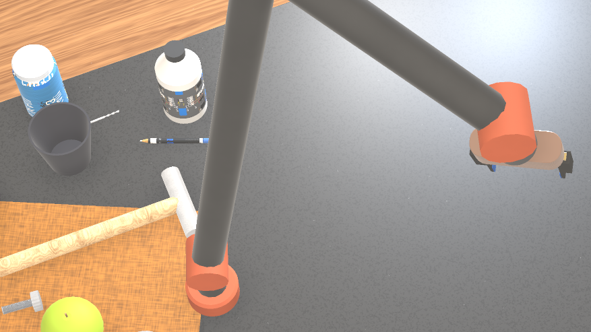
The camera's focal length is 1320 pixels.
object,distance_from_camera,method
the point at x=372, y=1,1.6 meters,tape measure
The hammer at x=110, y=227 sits 1.4 meters from the camera.
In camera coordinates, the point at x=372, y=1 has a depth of 1.6 meters.
